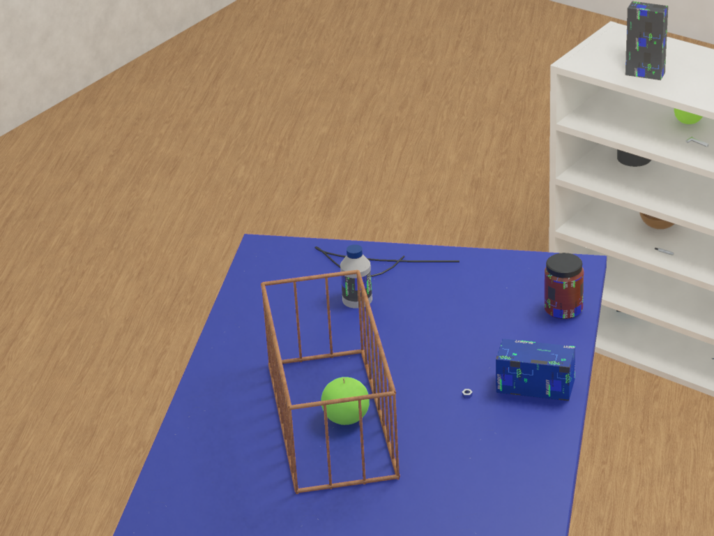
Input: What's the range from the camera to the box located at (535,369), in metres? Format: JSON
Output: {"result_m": 3.32}
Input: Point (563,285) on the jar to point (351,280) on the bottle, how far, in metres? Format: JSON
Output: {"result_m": 0.4}
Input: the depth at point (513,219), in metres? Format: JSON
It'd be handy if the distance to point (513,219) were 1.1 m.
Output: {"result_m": 5.61}
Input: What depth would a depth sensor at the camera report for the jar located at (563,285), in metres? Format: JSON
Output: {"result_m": 3.5}
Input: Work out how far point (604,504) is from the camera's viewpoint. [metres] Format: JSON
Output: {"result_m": 4.53}
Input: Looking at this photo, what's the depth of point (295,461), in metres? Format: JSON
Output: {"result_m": 3.13}
